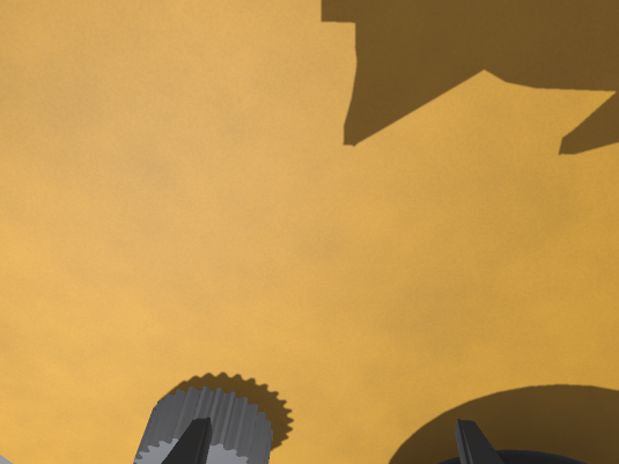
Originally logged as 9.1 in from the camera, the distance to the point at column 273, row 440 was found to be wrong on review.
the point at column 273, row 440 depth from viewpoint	9.4 in
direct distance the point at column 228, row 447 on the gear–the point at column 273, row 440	1.4 in
